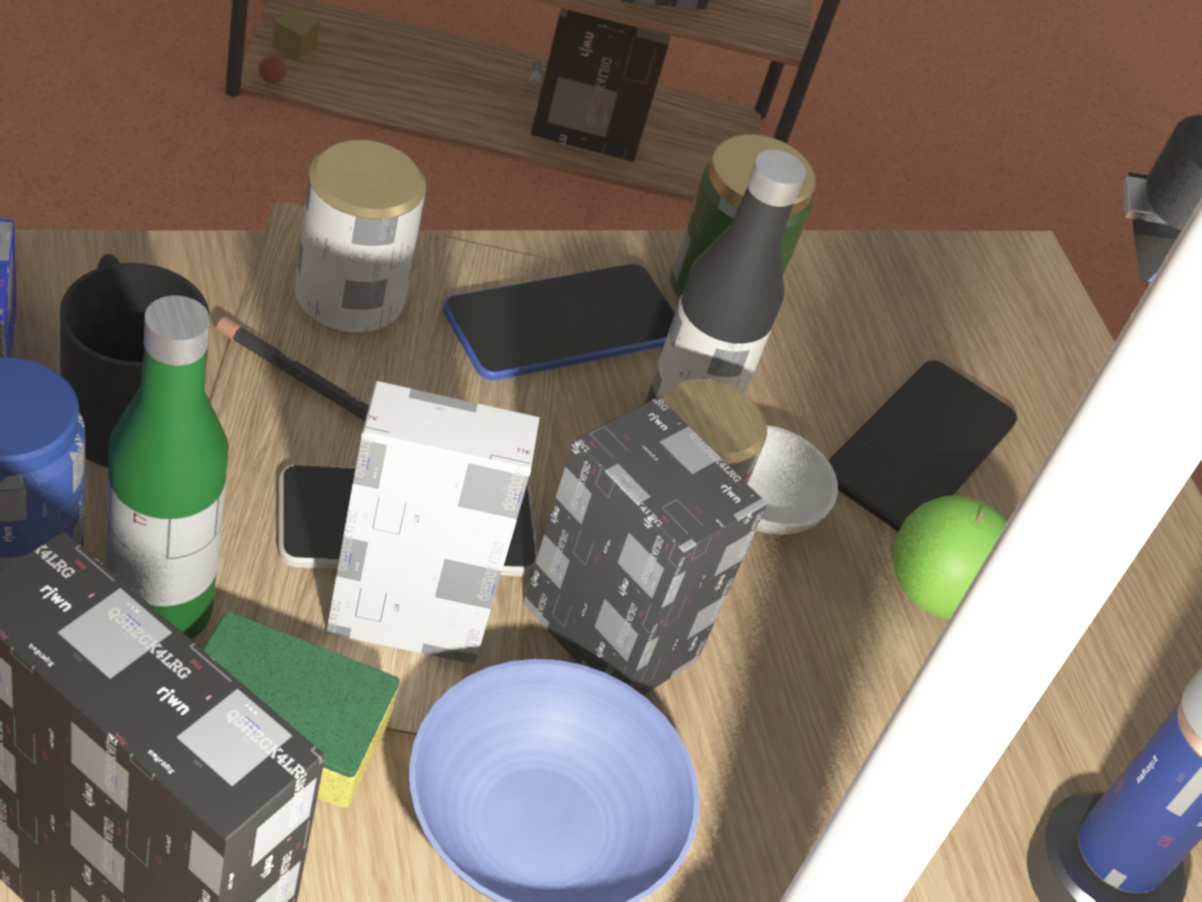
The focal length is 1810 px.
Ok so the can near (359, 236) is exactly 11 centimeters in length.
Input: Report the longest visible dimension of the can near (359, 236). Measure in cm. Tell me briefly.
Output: 11 centimeters.
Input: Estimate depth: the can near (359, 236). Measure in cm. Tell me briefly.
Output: 99 centimeters from the camera.
